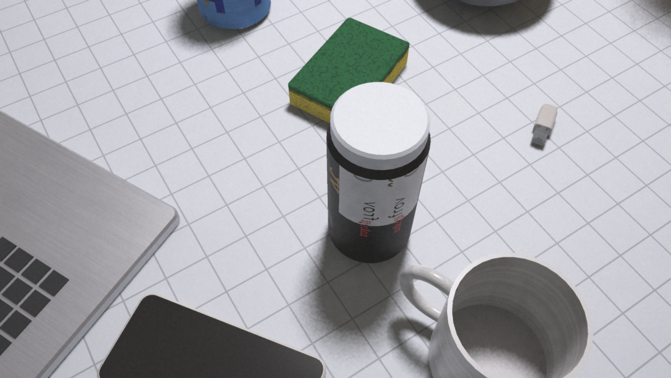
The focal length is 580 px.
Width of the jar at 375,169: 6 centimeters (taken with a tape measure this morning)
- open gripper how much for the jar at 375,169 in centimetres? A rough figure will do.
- 6 centimeters
